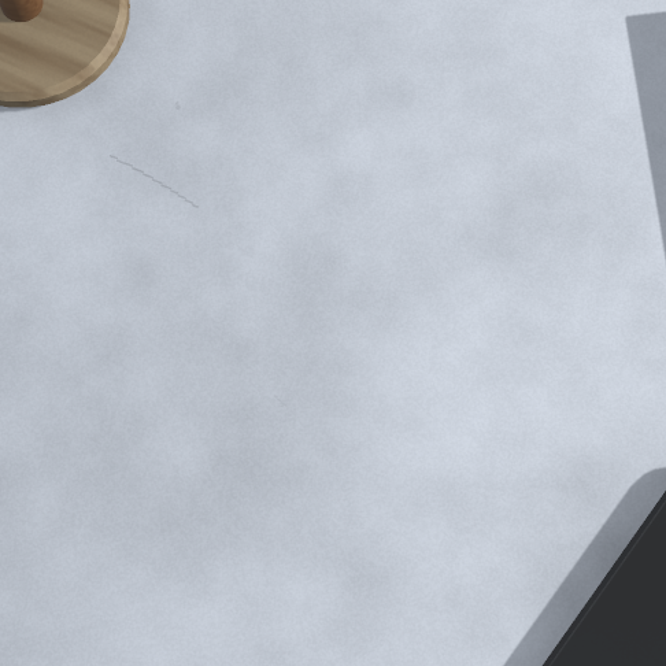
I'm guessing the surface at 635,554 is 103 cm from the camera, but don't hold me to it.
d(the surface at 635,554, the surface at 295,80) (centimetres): 17
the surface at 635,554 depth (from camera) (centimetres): 47
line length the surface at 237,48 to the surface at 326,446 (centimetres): 13
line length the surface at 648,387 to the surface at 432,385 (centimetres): 6
